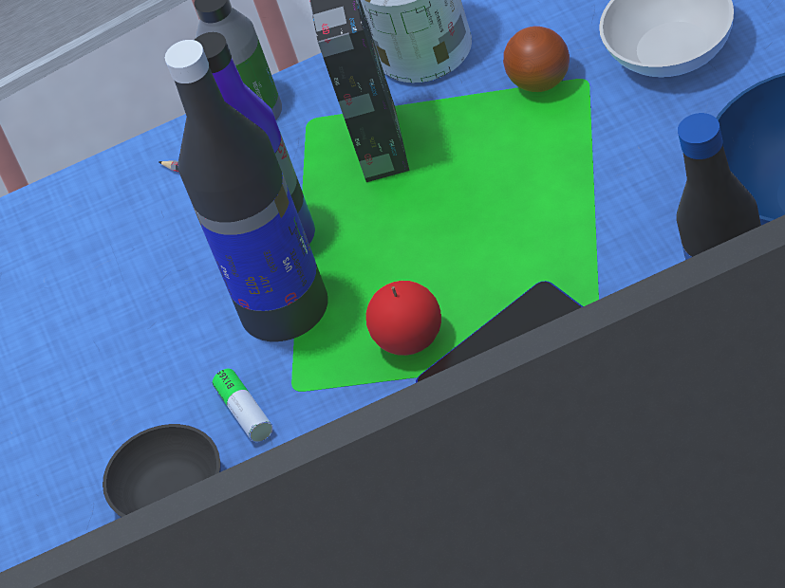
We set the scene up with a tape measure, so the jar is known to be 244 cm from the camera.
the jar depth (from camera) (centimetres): 244
